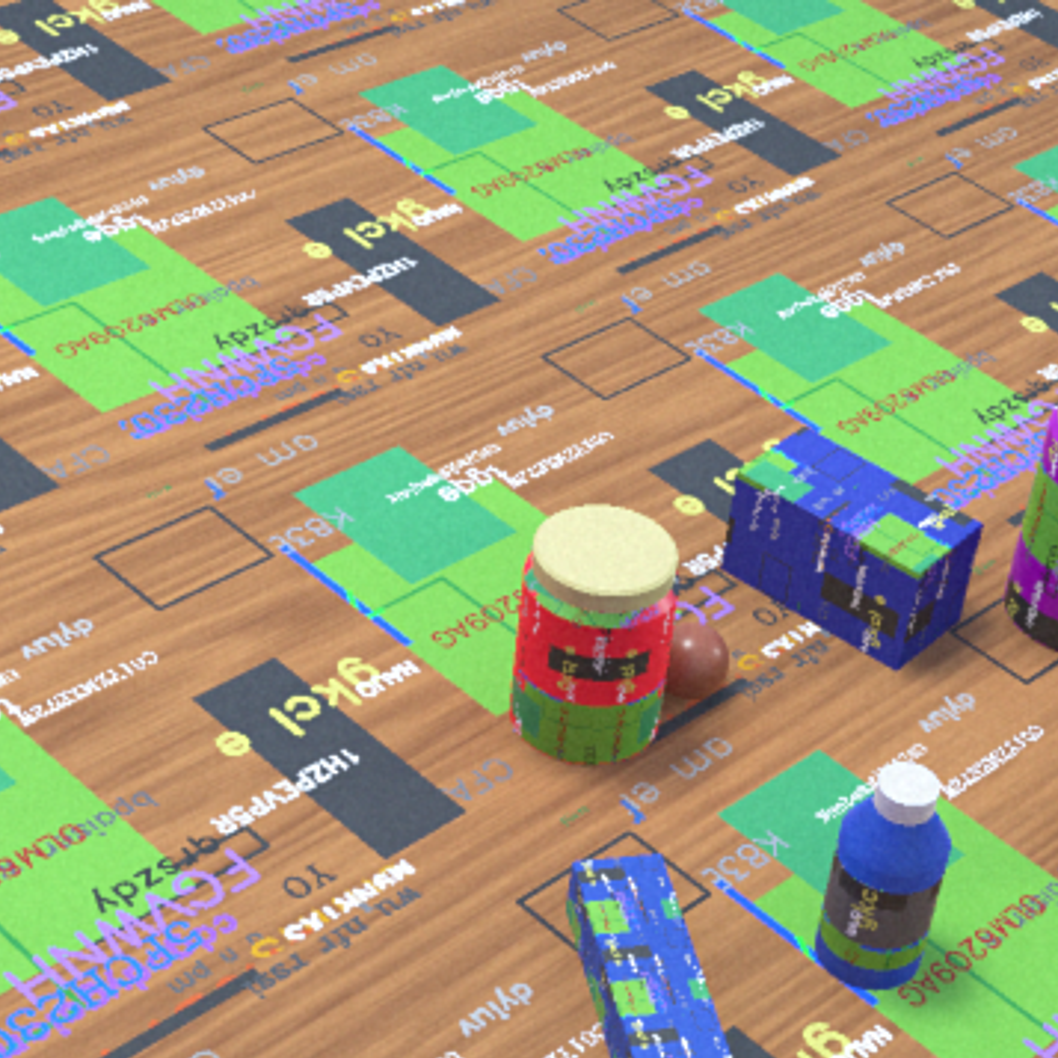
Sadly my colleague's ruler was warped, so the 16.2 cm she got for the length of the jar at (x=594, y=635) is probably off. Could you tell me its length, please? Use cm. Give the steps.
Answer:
Depth ≈ 134.1 cm
Endpoints: (580, 764), (609, 508)
Span in pixels = √((609 − 580)² + (764 − 508)²) = 258 px
Focal length ≈ 2560 px
True span = depth × span in pixels ÷ focal length = 134.1 × 258 ÷ 2560 = 13.5 cm
